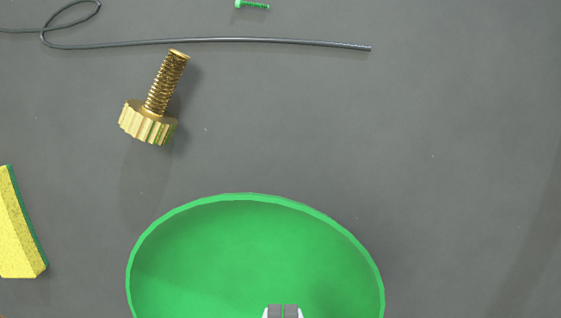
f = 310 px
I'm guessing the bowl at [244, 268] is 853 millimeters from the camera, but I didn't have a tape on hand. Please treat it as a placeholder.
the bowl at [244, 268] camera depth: 226 millimeters
